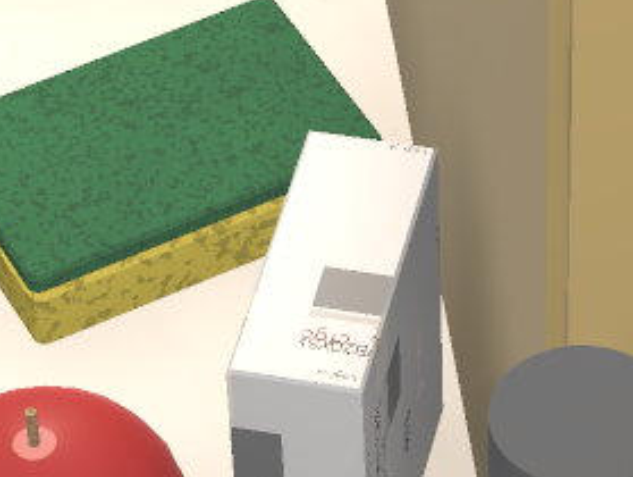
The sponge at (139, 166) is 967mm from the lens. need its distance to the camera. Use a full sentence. The depth of the sponge at (139, 166) is 967mm.
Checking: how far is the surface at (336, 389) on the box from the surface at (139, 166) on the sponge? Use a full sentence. Measured point to point, the surface at (336, 389) on the box and the surface at (139, 166) on the sponge are 150mm apart.
